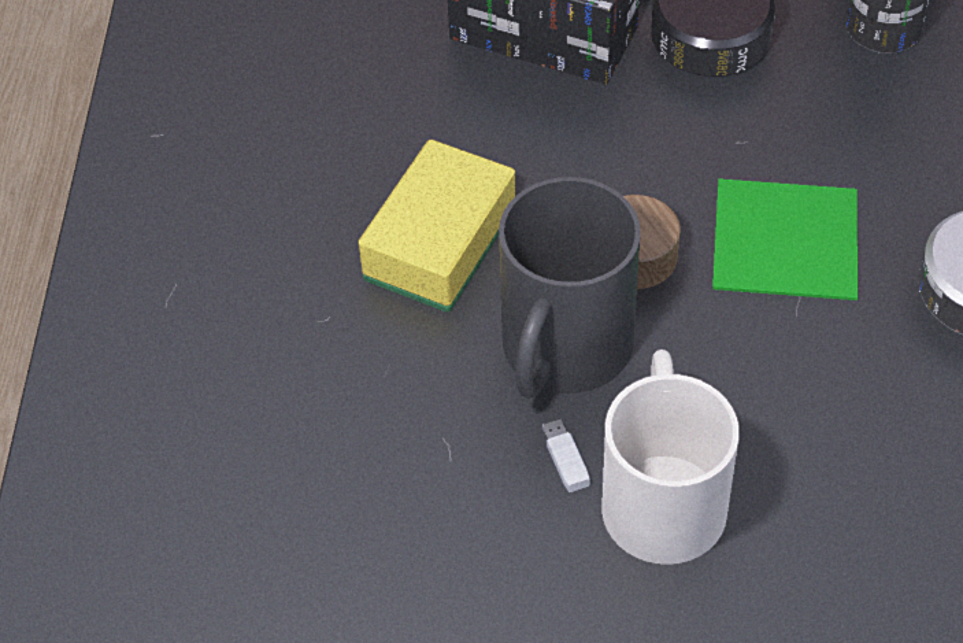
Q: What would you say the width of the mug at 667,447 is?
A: About 7 centimeters
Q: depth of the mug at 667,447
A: About 109.5 centimeters
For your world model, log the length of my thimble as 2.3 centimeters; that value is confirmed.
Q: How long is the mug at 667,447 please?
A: About 10.6 centimeters
